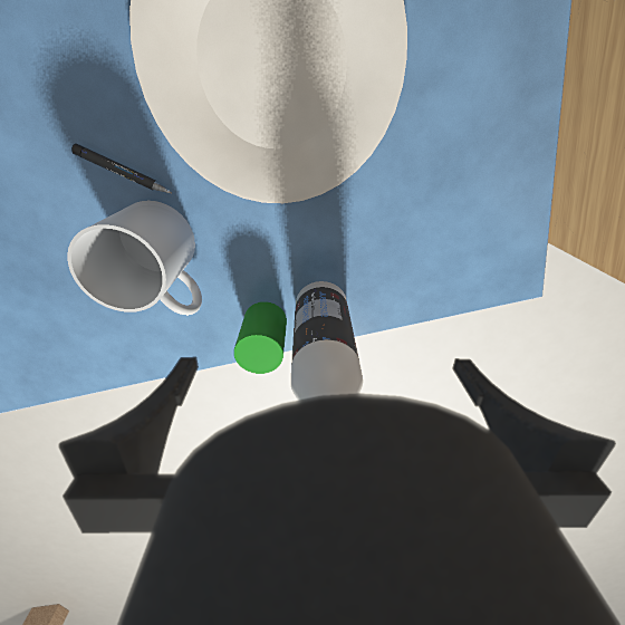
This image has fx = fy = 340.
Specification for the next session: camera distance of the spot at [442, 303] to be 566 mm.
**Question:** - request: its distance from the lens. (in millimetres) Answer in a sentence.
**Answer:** The camera is separated from the spot at [442, 303] by 412 mm.

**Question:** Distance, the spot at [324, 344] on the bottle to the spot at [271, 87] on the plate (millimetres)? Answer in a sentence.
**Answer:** Going straight from the spot at [324, 344] on the bottle to the spot at [271, 87] on the plate covers 228 mm.

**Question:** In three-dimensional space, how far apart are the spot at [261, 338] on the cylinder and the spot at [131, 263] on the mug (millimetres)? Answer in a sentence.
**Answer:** A string stretched from the spot at [261, 338] on the cylinder to the spot at [131, 263] on the mug would measure 166 mm.

